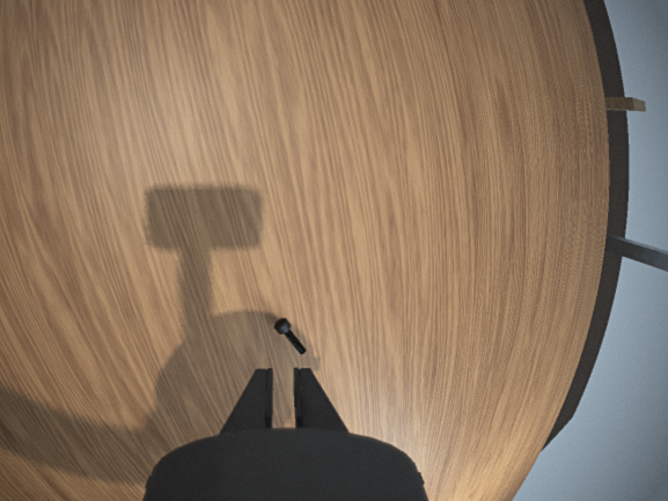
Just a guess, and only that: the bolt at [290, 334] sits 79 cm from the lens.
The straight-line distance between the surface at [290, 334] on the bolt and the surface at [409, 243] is 10 cm.
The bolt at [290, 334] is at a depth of 19 cm.
